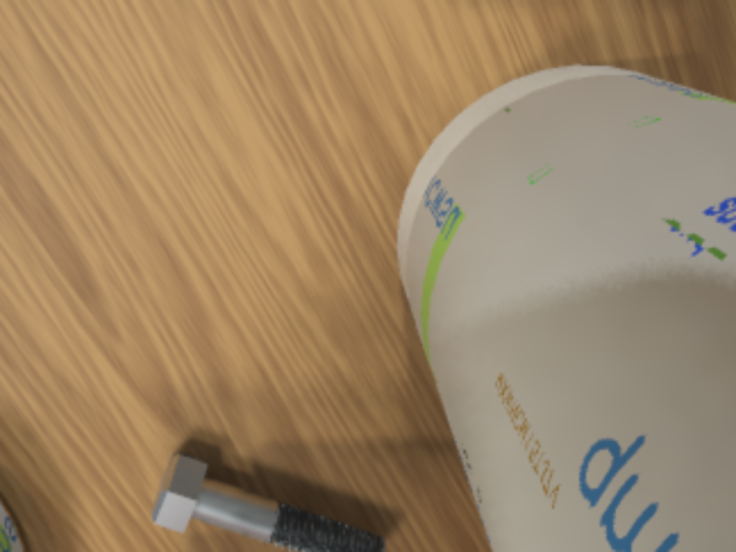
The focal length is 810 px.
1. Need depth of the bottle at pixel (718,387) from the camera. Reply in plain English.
Depth: 2.5 inches.
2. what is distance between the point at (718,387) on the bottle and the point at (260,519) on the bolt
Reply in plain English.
The distance is about 5.3 inches.
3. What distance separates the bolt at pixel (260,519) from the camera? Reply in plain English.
7.1 inches or so.
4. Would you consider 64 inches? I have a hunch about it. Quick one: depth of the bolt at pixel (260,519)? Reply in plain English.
Somewhere near 7.1 inches.
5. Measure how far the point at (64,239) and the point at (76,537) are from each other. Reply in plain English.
Estimated: 3 inches.
